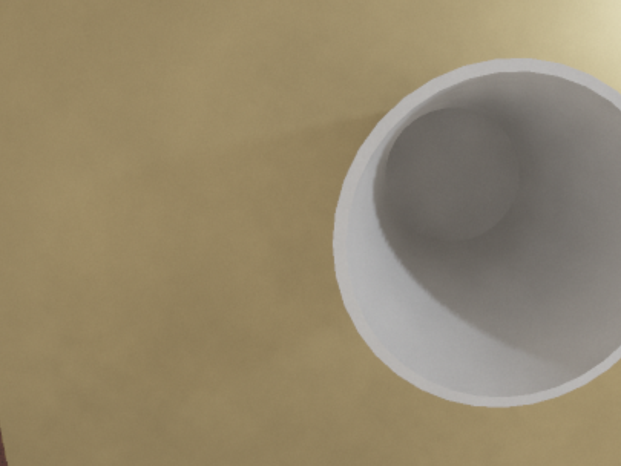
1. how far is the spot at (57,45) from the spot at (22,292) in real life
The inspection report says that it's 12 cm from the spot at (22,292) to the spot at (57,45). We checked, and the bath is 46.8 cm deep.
12 cm
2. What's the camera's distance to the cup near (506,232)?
23.8 cm
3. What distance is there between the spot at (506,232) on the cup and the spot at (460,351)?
8.4 cm
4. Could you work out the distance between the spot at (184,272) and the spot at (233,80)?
8.7 cm
